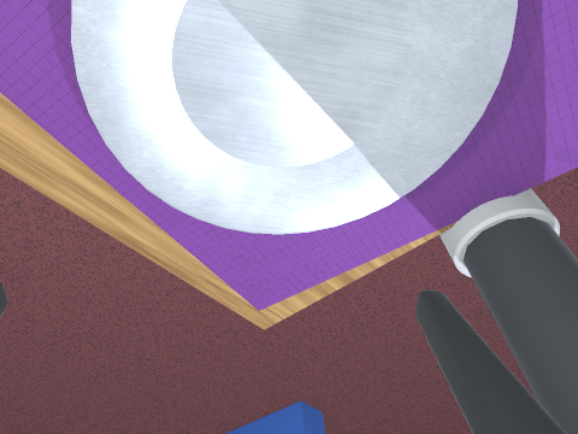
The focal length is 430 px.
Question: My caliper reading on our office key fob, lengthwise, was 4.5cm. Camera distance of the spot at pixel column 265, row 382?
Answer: Roughly 196.7cm

